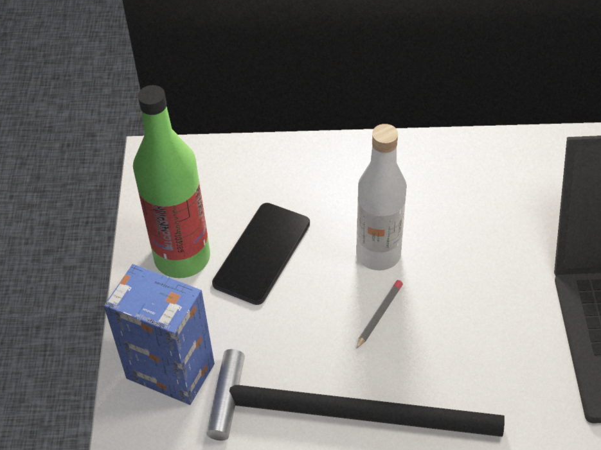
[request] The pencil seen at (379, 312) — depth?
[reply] Depth: 1.34 meters.
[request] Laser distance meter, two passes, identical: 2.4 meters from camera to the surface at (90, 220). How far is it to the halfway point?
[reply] Going by the figure you gave, it's 1.2 meters.
